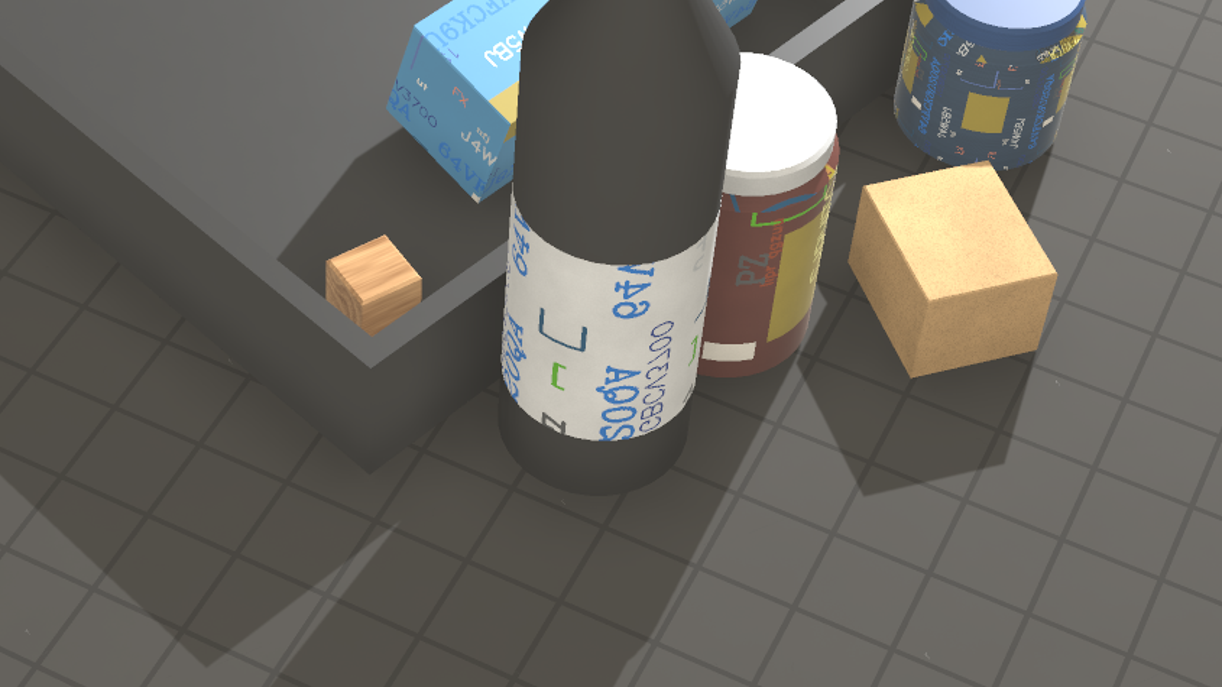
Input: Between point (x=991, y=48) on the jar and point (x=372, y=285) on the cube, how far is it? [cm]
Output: 32 centimetres
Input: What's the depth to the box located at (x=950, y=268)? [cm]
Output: 127.4 centimetres
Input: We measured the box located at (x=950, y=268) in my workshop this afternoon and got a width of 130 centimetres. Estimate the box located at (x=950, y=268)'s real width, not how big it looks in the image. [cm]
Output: 130 centimetres can't be right. It looks like about 8.7 centimetres.
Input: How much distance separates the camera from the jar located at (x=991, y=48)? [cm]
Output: 133 centimetres
